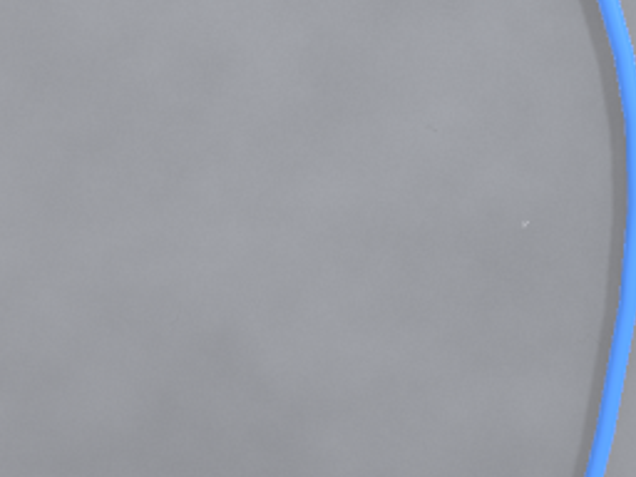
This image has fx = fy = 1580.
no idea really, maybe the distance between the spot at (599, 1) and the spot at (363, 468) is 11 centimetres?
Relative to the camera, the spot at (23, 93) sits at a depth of 39 centimetres.
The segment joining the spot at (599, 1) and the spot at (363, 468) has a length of 14 centimetres.
